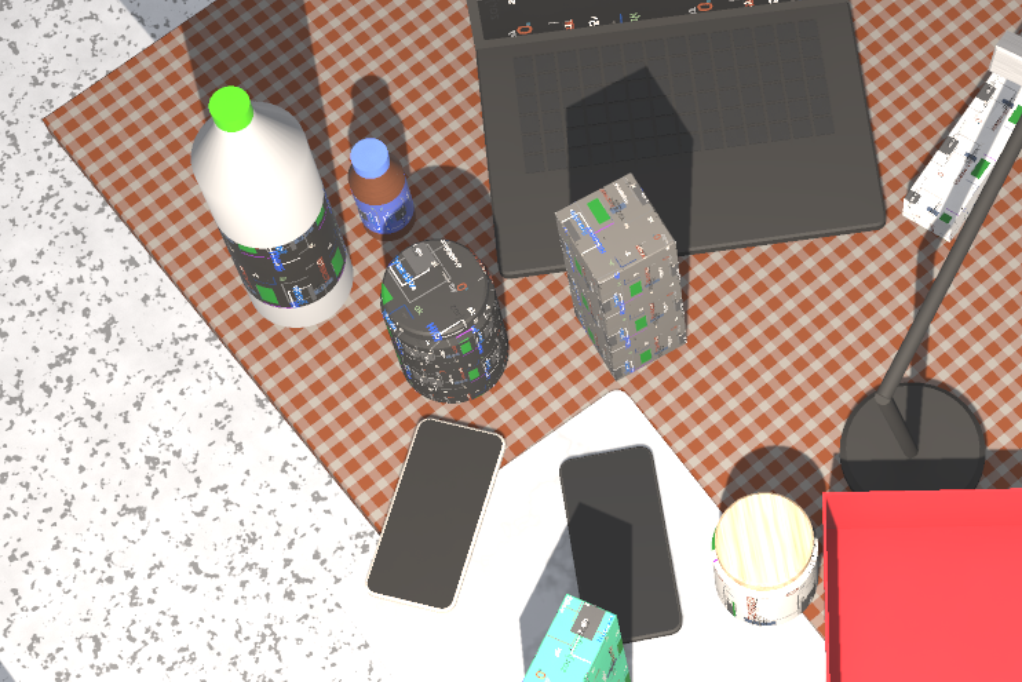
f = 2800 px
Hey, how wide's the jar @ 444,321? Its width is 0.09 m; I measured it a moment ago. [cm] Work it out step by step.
Actual size = 9.0 cm (given)
No estimate is needed, so the answer is 9.0 cm.
